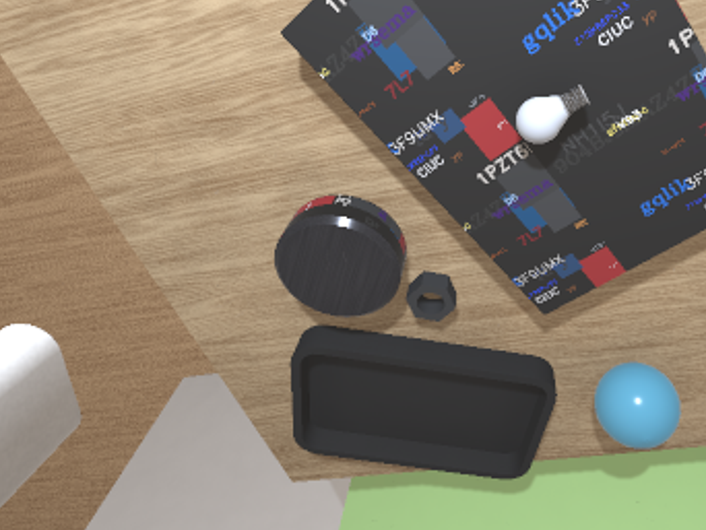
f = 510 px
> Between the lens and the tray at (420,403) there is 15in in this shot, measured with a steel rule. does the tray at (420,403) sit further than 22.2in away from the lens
Nope
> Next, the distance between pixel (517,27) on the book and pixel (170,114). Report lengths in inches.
7.2
